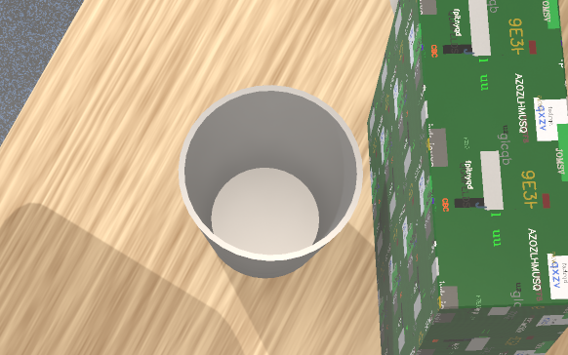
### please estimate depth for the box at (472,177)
76.3 cm

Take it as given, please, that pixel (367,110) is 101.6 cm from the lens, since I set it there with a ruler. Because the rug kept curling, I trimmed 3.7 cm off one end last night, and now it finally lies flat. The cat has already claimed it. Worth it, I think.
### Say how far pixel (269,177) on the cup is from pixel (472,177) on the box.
25 cm

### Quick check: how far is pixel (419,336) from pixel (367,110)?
23 cm

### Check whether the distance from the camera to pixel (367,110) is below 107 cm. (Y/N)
Y

